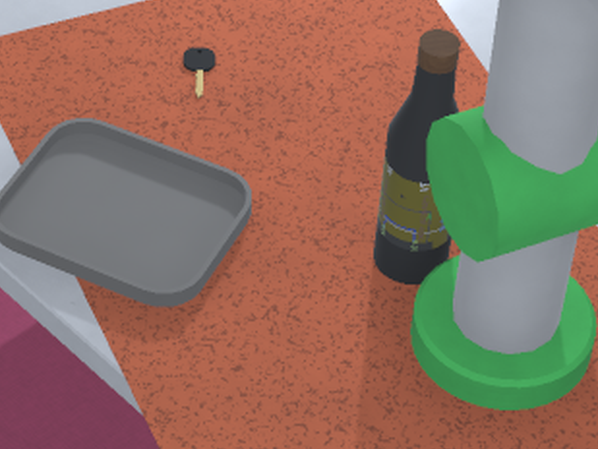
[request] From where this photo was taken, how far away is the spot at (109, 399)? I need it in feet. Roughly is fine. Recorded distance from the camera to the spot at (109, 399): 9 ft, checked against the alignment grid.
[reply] 9
